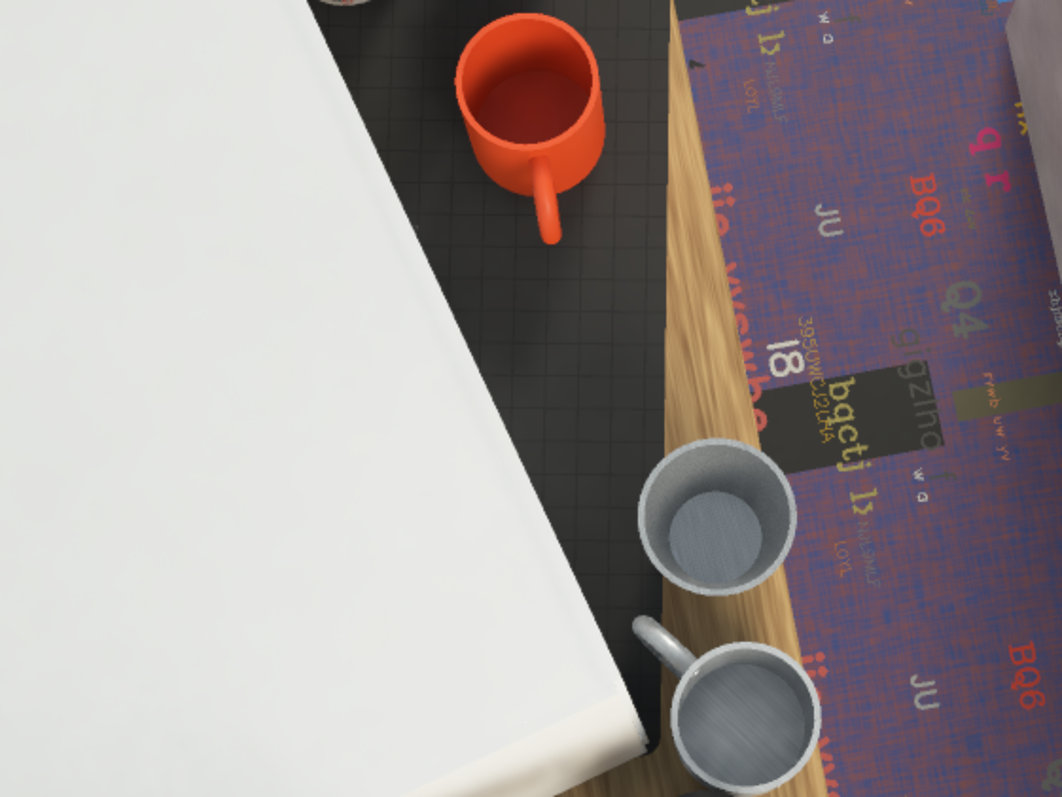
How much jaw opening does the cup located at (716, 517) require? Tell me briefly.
Around 75 mm across.
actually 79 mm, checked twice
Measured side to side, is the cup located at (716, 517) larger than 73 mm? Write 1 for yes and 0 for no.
1
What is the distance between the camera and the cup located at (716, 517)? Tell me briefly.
1254 mm from the camera.
